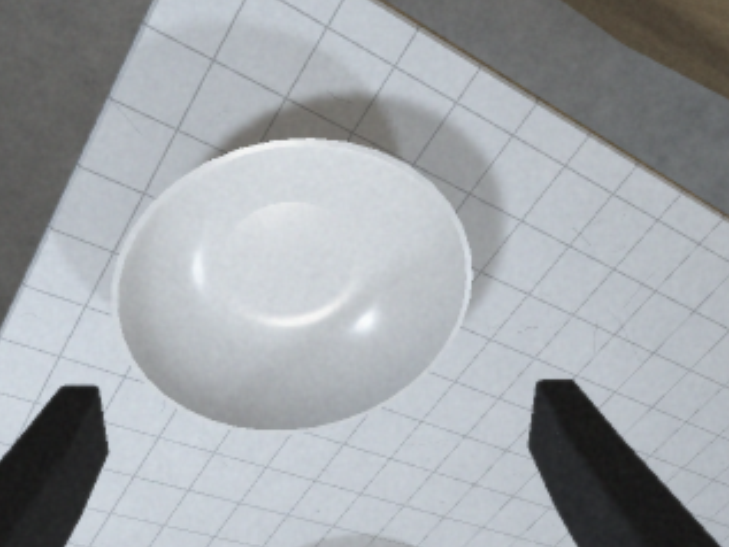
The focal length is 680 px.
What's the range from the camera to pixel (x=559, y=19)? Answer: 127.3 cm
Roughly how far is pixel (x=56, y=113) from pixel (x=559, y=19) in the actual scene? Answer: 94 cm
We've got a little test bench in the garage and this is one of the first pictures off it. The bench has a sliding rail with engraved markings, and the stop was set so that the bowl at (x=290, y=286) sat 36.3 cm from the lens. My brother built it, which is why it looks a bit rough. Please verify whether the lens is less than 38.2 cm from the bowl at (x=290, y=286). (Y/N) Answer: Y
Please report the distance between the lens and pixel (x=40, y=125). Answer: 115.7 cm
